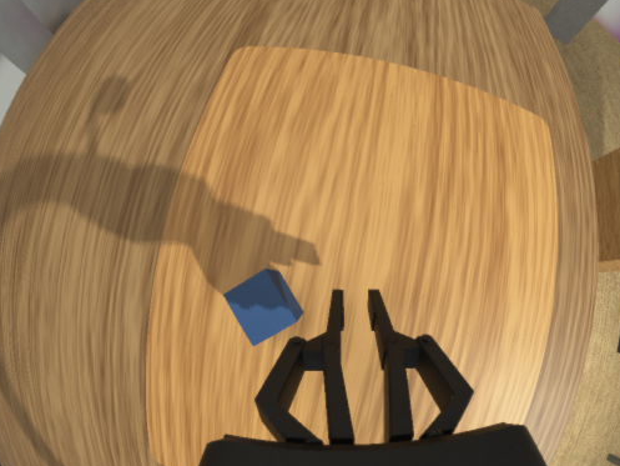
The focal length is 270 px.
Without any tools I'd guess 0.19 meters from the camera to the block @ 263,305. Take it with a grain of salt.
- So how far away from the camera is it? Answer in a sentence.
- It's about 0.158 meters away.
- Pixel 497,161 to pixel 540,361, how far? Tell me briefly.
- Close to 0.208 meters.
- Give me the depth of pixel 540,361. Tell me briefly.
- Depth: 0.176 meters.
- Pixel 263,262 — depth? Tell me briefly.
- Roughly 0.211 meters from the viewpoint.
